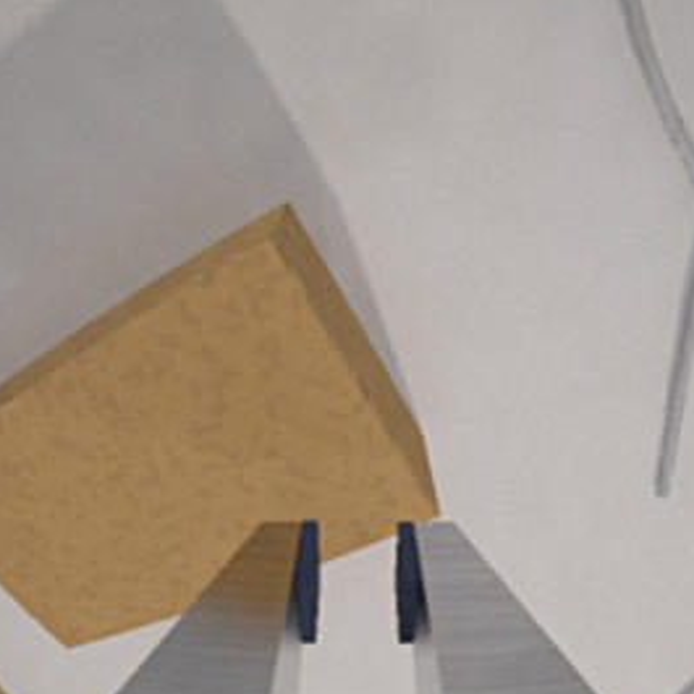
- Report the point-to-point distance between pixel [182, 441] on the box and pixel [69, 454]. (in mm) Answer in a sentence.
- It comes to 26 mm.
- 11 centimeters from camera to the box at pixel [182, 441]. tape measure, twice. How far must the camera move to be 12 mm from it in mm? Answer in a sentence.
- That comes to 98 mm.
